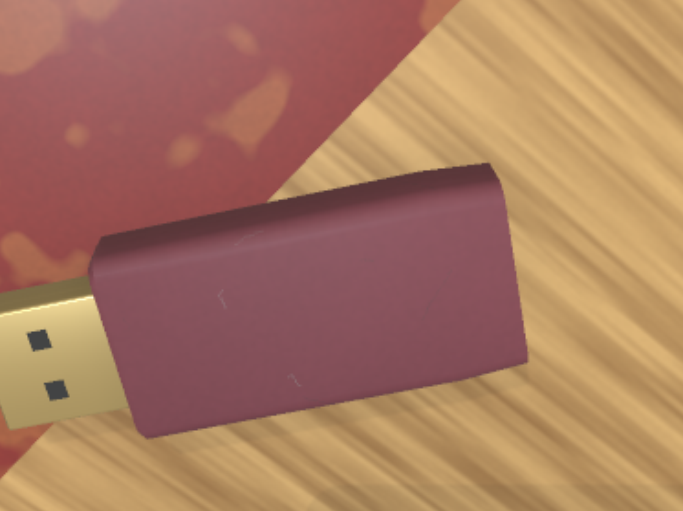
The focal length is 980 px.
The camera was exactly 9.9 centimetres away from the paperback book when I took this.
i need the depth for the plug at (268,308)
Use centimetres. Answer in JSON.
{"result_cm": 8.4}
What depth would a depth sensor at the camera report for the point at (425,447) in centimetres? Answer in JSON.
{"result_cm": 10}
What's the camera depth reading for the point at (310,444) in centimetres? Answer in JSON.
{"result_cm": 10}
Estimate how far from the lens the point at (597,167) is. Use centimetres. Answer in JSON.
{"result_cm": 8.9}
